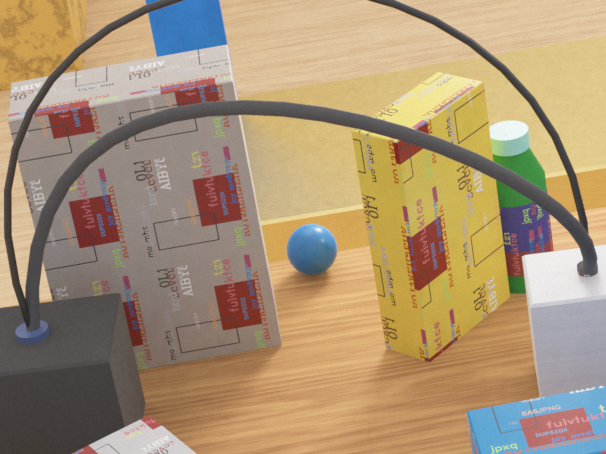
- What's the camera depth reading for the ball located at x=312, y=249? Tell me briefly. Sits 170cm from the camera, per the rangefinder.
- Depth: 170cm.
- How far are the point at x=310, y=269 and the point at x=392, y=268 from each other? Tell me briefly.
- 16cm
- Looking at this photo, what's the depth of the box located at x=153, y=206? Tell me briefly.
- The camera is 157cm from the box located at x=153, y=206.
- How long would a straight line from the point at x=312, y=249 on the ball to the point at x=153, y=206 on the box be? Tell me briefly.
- 18cm
